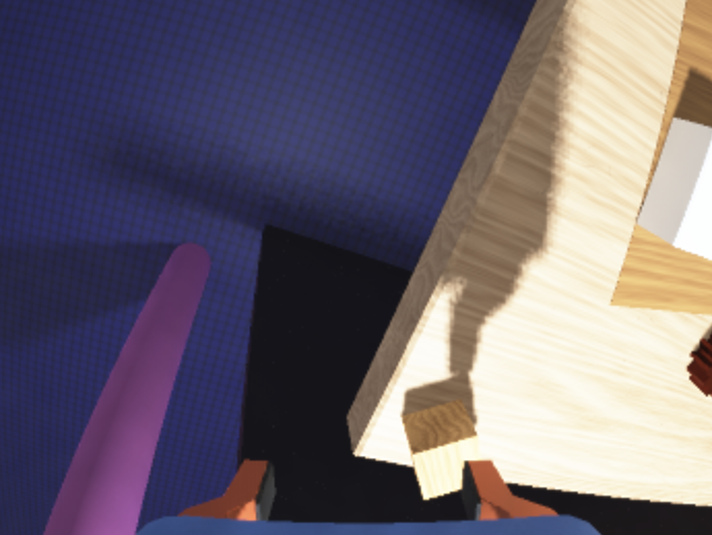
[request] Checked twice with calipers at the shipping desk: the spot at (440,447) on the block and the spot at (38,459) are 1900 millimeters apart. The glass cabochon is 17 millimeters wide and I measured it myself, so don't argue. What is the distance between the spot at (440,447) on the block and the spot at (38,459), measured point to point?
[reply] 1900 millimeters
